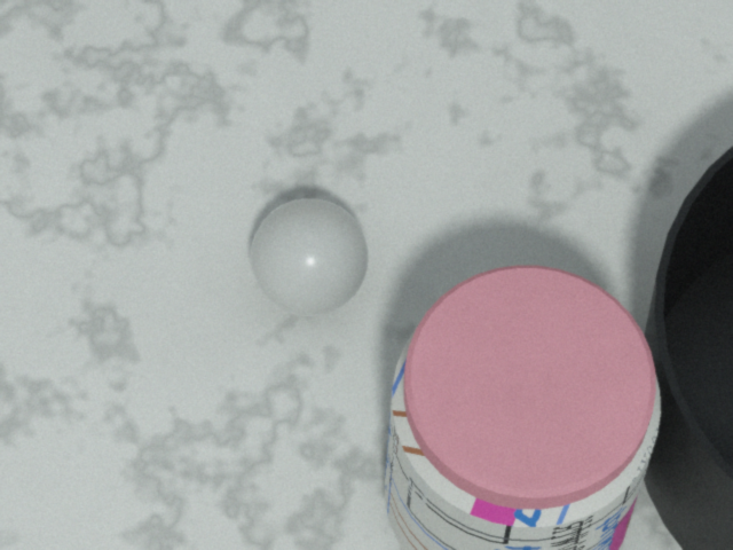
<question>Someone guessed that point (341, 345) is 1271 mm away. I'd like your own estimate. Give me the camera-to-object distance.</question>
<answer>1066 mm</answer>
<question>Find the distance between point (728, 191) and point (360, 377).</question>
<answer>151 mm</answer>
